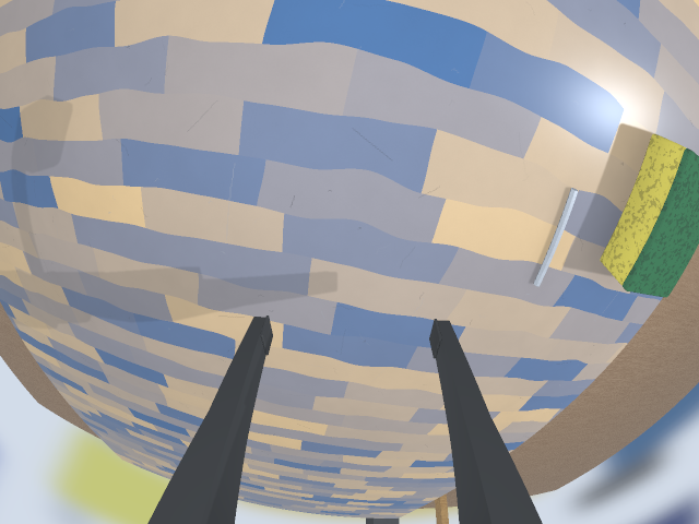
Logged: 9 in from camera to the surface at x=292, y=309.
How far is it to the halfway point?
4.5 in
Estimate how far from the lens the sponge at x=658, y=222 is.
5.2 in
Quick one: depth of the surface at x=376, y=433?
13.5 in
